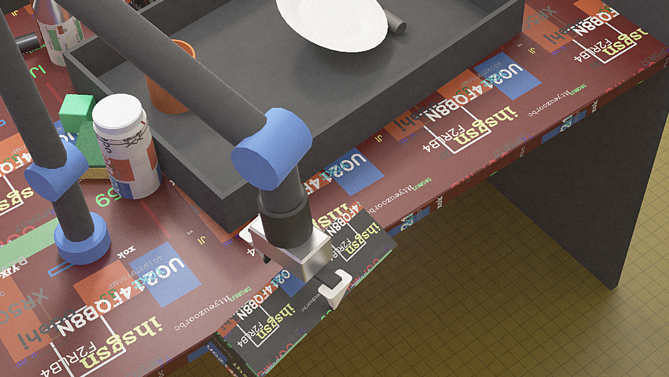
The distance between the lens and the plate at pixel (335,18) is 161.8 cm.
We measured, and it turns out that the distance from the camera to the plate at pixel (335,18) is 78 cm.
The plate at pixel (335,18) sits 78 cm from the camera.
